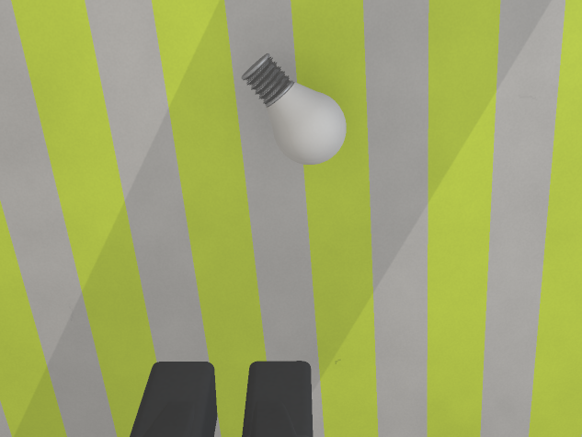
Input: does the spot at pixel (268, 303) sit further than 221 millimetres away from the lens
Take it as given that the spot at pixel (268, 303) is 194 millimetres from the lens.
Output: no
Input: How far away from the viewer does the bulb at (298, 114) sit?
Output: approximately 154 millimetres
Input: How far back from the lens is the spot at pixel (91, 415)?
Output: approximately 212 millimetres
